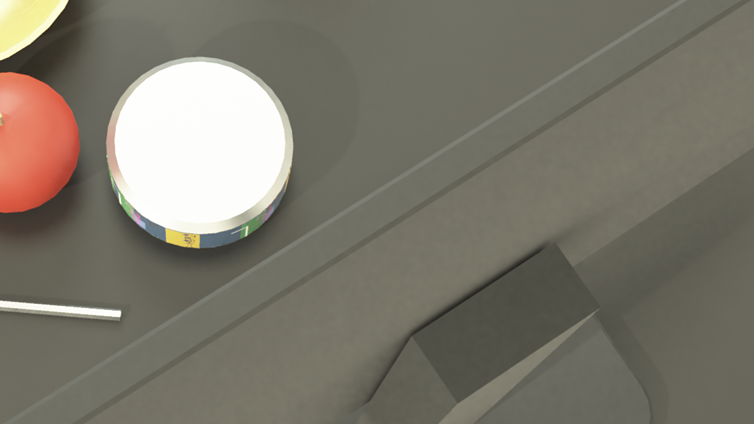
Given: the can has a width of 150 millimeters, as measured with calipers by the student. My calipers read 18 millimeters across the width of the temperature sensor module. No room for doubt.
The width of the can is 150 millimeters.
